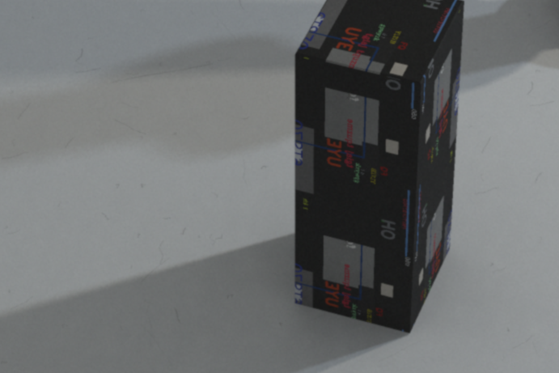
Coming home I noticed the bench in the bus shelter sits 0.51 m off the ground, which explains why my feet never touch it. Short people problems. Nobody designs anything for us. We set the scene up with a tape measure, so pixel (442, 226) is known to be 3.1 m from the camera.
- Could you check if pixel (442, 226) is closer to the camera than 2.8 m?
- no
